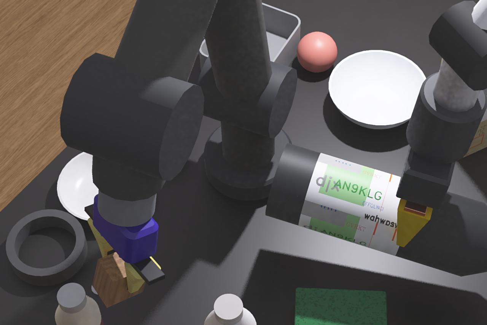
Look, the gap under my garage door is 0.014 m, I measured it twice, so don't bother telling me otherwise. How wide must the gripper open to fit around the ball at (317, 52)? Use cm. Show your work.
Distance from the camera ≈ 141.9 cm
Endpoints: (296, 52), (337, 52)
Apparent size = 337 - 296 = 41 px
Focal length ≈ 1020 px
Actual size = distance from the camera × apparent size / focal length = 141.9 × 41 / 1020 = 5.7 cm
